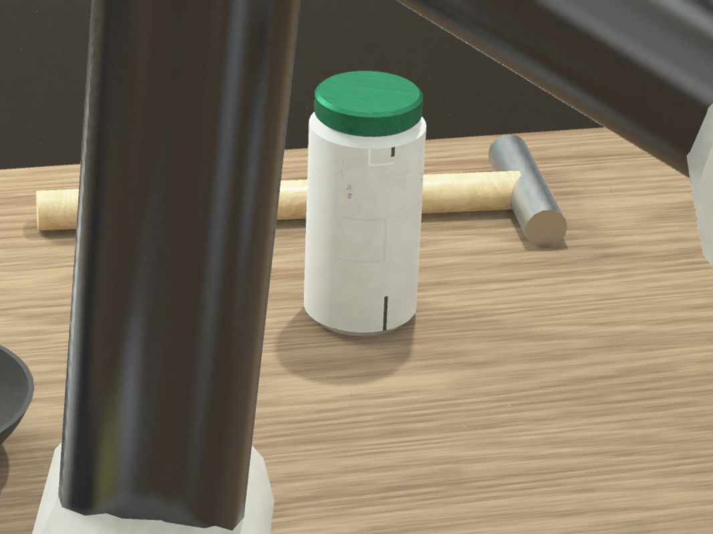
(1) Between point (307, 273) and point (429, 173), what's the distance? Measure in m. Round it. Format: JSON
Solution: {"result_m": 0.2}
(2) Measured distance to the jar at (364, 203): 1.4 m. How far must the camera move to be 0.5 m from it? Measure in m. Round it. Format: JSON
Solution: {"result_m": 0.9}
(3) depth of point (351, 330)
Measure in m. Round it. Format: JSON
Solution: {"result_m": 1.4}
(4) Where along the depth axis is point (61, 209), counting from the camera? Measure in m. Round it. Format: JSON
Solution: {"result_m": 1.5}
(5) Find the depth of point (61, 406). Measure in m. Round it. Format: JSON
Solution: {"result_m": 1.4}
